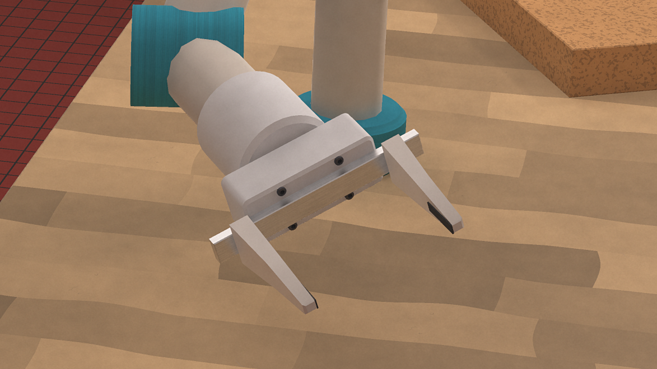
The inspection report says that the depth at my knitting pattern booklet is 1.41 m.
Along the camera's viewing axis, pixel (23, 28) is 3.66 m out.
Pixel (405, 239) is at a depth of 1.5 m.
